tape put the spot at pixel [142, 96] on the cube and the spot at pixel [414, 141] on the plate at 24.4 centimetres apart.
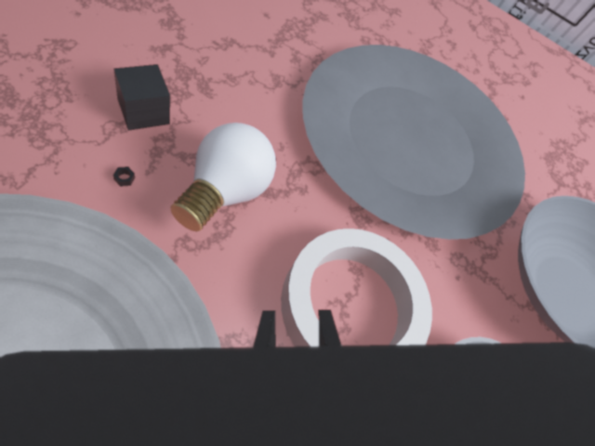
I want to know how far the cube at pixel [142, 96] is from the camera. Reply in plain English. 31.9 centimetres.
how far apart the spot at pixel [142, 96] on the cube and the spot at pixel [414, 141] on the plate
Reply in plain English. Based on your figure, 24.4 centimetres.
